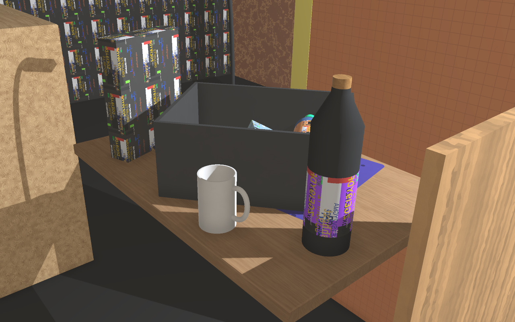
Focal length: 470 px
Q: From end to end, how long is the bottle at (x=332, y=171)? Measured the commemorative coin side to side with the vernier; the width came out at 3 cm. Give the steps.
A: Depth ≈ 77.6 cm
Endpoints: (325, 256), (342, 74)
Size in the image = √((342 - 325)² + (256 - 74)²) = 183 px
Real size = depth · size in the image / focal length = 77.6 · 183 / 470 = 30.2 cm
